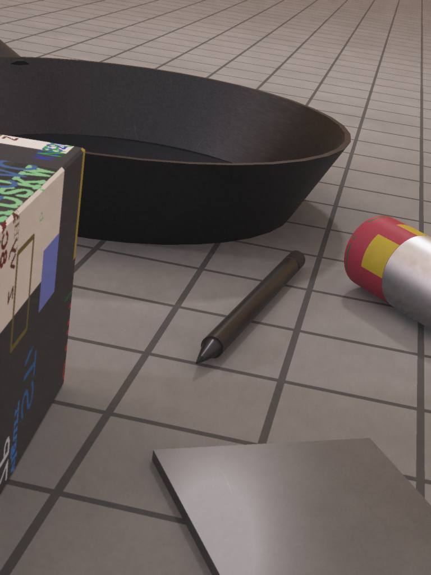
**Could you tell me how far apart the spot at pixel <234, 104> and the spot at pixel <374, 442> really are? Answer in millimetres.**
353

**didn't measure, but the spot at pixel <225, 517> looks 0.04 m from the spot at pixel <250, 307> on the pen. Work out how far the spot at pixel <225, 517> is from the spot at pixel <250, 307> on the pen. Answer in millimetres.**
138

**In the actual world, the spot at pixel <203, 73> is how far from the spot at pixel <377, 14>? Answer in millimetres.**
923

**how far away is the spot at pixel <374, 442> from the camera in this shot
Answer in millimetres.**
324

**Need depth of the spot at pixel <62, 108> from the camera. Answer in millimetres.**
636

